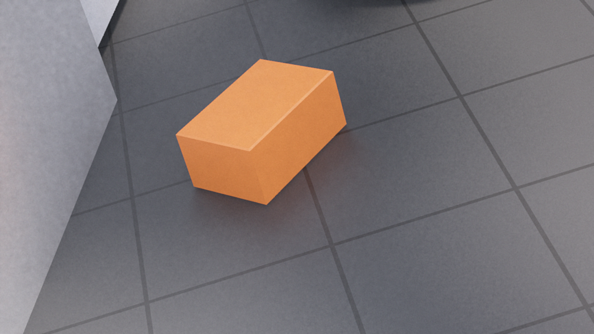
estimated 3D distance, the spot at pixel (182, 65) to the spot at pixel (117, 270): 5 in.
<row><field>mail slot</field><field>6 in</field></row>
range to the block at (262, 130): 16 in.
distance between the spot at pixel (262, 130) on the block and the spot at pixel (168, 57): 5 in.
